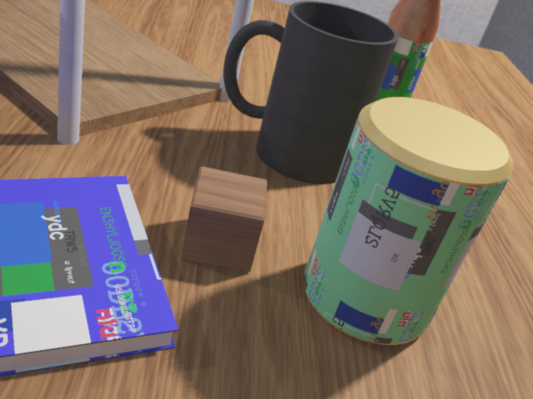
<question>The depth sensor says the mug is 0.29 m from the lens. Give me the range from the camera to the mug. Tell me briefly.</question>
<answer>It's 0.29 m away.</answer>
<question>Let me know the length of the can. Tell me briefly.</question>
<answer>It's 0.097 m long.</answer>
